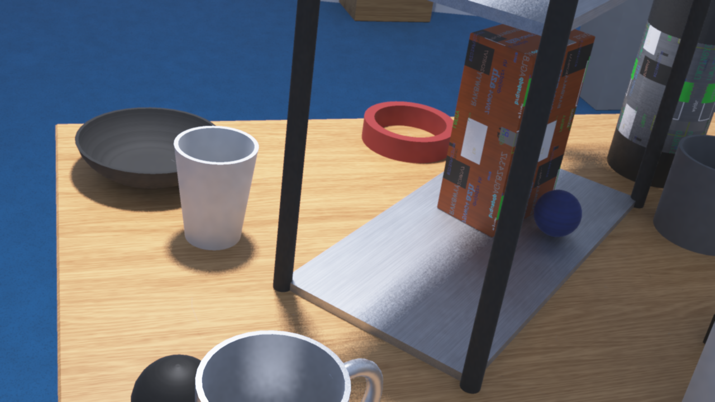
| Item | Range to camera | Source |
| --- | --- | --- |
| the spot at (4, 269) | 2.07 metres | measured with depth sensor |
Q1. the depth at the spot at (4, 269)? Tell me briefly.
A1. Depth: 2.07 metres.

